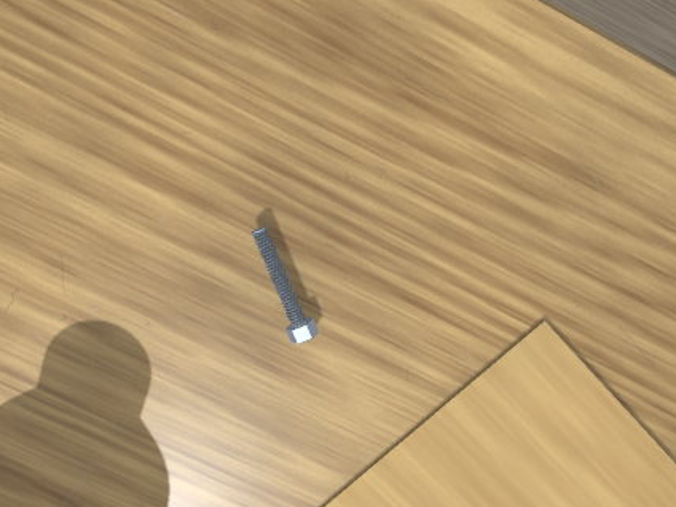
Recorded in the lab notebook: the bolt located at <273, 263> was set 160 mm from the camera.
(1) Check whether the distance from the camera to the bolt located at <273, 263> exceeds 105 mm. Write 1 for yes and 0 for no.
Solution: 1
